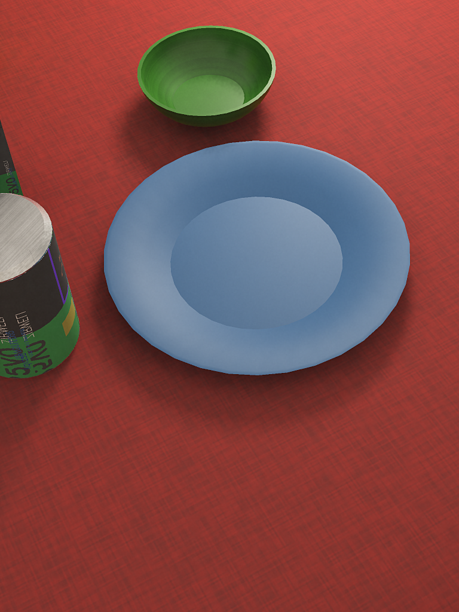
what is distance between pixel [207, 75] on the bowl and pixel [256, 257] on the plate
about 209 mm
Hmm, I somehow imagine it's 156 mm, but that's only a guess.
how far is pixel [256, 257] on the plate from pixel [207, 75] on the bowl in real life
about 209 mm
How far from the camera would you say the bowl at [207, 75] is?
about 833 mm
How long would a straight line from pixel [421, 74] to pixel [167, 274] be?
about 299 mm
